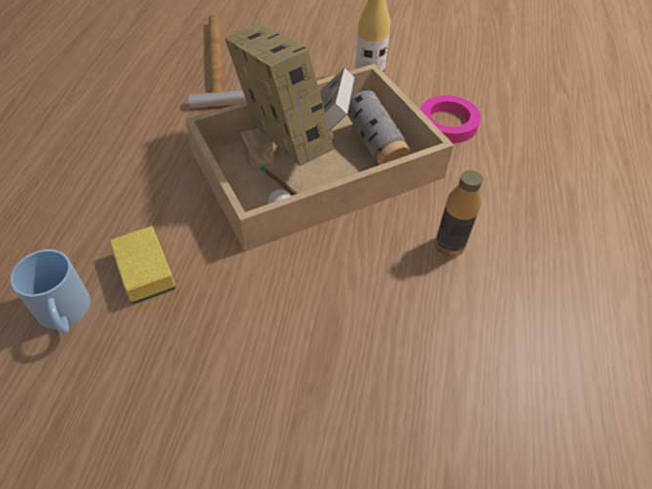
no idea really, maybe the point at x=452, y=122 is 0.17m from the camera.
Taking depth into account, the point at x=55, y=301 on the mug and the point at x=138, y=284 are 0.11m apart.
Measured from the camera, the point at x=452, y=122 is 1.08m away.
